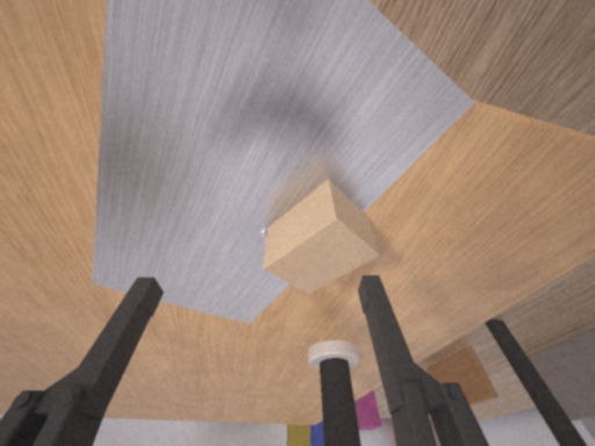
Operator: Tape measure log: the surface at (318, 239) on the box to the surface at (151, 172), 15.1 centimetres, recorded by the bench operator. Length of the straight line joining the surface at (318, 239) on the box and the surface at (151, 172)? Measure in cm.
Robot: 15.1 centimetres
